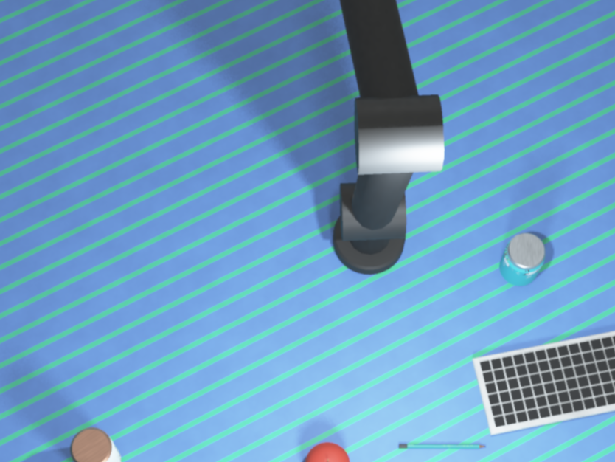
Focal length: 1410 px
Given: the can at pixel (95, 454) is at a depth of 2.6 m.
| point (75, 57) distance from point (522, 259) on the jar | 1.1 m |
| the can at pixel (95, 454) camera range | 2.6 m |
